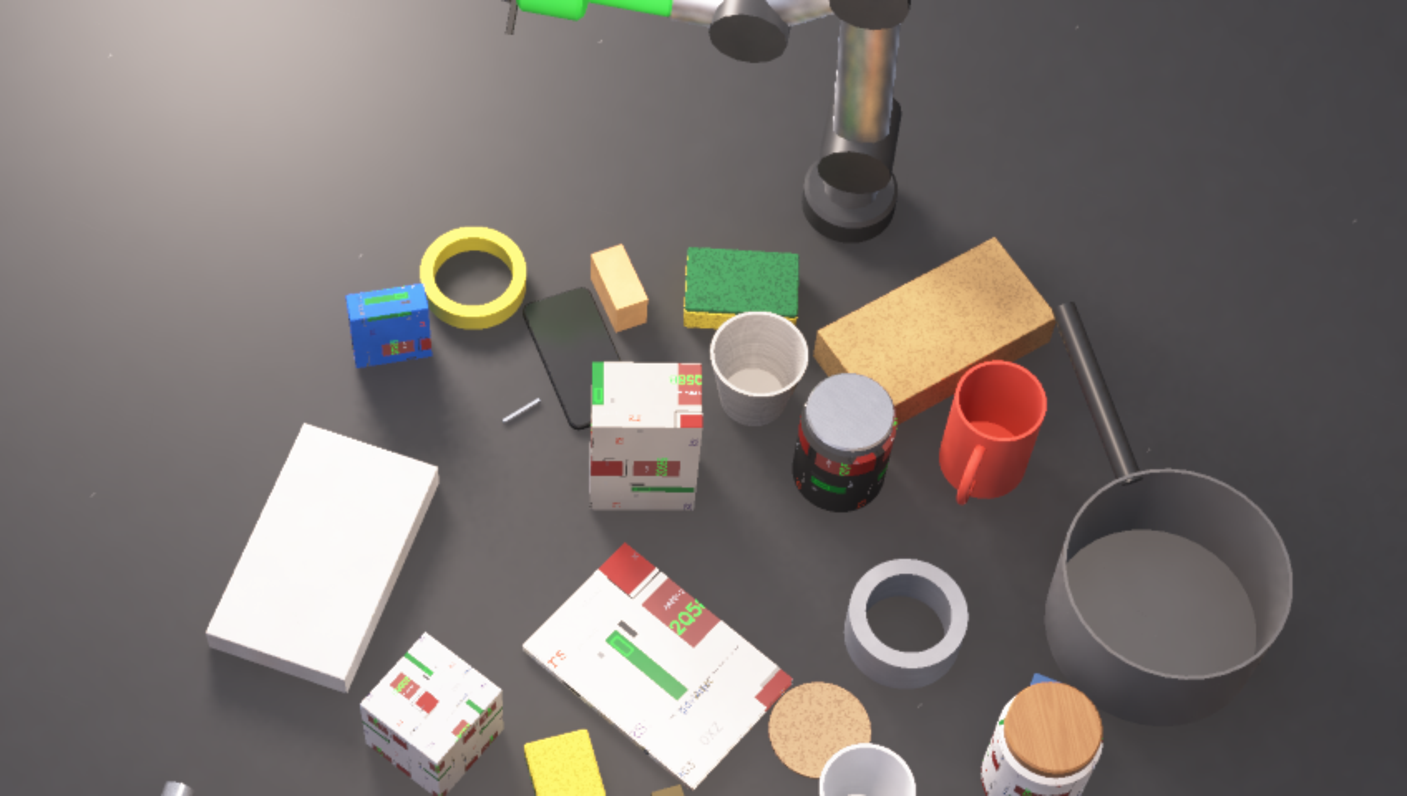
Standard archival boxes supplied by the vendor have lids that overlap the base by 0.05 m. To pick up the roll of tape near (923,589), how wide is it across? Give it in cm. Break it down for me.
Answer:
Depth ≈ 236.6 cm
Edges: (848, 609), (962, 638)
Size in pixels = √((962 − 848)² + (638 − 609)²) = 118 px
Focal length ≈ 2700 px
Actual size = depth × size in pixels / focal length = 236.6 × 118 / 2700 = 10.3 cm
